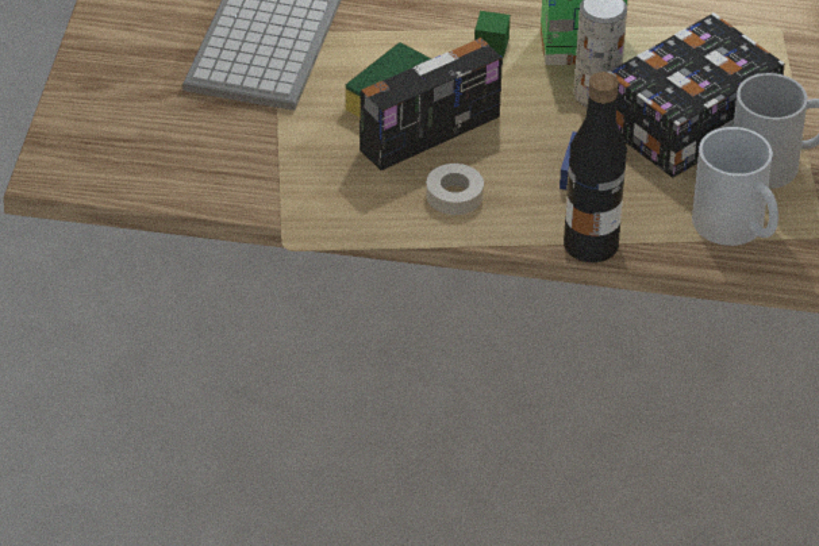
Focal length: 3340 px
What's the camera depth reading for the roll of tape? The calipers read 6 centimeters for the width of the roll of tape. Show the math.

Physical size ≈ 6.0 cm (as stated)
Endpoints: (427, 189), (483, 189)
Apparent size = 483 - 427 = 56 px
Depth = focal length × physical size / apparent size = 3340 × 6.0 / 56 = 357.9 cm
